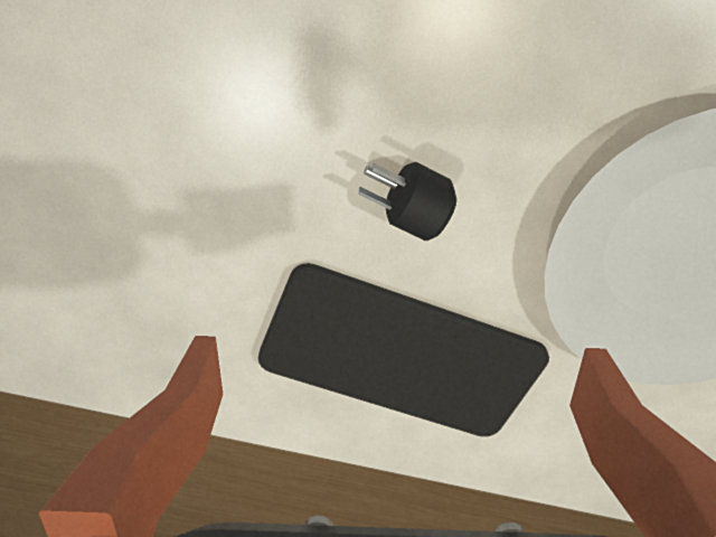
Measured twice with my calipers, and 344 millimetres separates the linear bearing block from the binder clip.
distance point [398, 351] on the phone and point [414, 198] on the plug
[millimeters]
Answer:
Around 107 millimetres.
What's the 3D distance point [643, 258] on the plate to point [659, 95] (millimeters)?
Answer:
Around 83 millimetres.
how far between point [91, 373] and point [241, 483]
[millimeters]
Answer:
Around 1174 millimetres.
